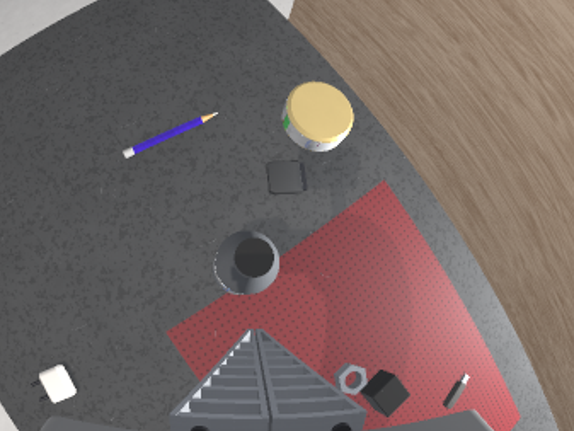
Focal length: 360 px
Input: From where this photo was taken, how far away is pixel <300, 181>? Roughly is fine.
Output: Around 42 centimeters
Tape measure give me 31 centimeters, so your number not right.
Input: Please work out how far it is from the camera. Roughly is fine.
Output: 31 centimeters
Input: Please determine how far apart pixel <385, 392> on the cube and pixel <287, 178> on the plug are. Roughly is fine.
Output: Around 20 centimeters
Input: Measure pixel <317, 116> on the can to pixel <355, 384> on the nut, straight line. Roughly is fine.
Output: Around 23 centimeters
